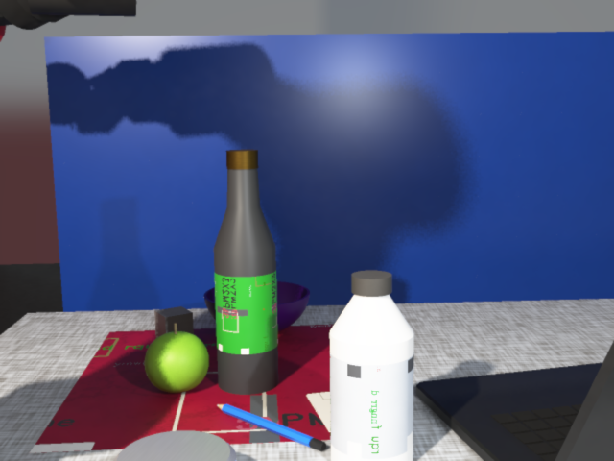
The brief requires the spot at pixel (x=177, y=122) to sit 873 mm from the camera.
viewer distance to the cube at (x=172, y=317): 843 mm
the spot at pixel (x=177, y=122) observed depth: 1157 mm
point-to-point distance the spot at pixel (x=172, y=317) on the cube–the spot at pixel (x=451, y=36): 642 mm
